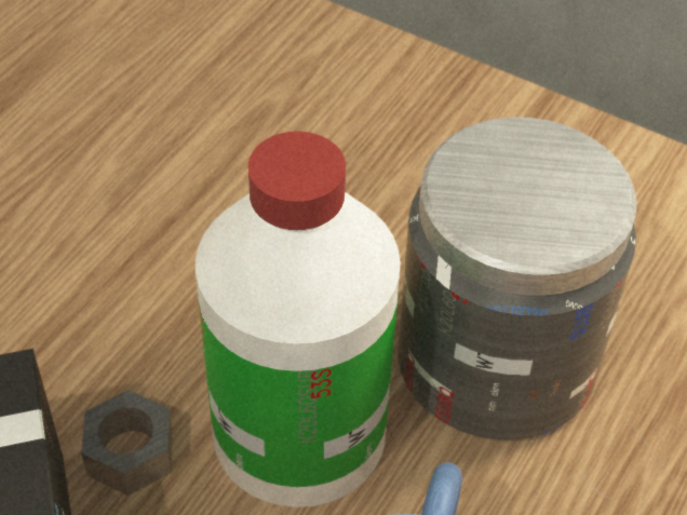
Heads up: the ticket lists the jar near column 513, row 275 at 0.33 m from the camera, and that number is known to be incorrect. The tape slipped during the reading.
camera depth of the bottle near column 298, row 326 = 0.405 m
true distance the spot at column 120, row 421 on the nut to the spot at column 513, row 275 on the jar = 0.17 m
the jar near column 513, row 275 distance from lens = 0.43 m
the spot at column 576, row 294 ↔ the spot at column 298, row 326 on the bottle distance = 0.101 m
